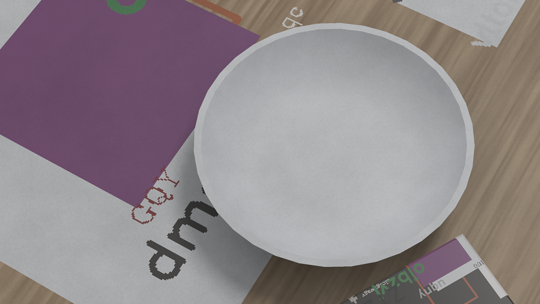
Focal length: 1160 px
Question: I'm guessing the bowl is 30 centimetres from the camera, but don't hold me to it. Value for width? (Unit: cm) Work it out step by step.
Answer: Depth ≈ 46.6 cm
Edges: (194, 148), (473, 141)
Span in pixels = √((473 − 194)² + (148 − 141)²) = 279 px
Actual span = depth × span in pixels ÷ focal length = 46.6 × 279 ÷ 1160 = 11.2 cm
